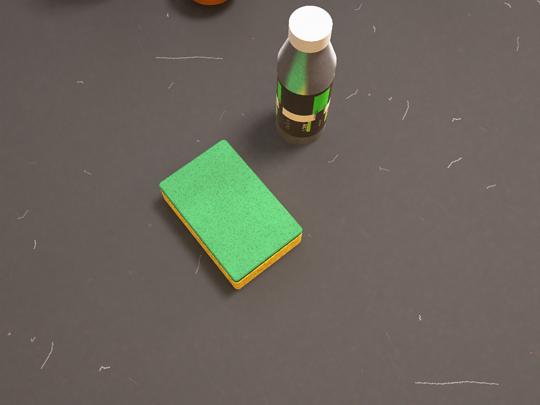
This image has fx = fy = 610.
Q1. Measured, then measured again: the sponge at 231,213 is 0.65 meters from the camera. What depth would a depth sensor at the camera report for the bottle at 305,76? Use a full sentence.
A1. Relative to the camera, the bottle at 305,76 sits at a depth of 0.596 meters.

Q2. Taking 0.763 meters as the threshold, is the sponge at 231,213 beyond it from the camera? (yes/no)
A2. no

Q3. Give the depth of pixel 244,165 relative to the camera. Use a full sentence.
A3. The depth of pixel 244,165 is 0.672 meters.

